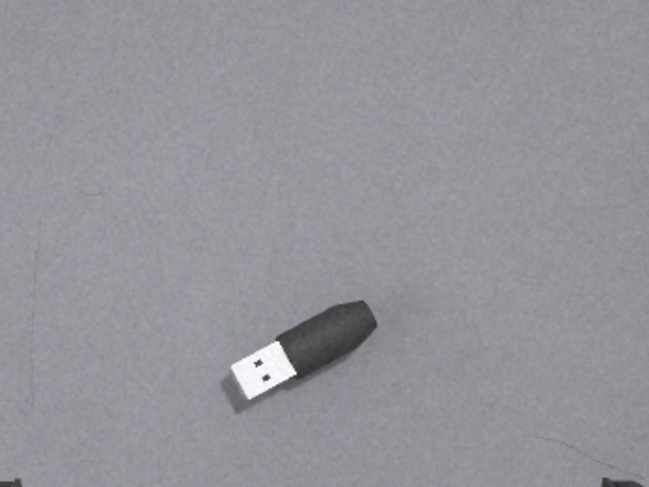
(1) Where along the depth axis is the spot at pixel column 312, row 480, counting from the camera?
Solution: Roughly 19.8 cm
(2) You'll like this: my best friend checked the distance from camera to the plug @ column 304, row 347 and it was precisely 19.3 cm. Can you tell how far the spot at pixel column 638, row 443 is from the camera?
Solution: Roughly 21.1 cm
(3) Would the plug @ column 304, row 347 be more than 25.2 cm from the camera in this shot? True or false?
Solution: False
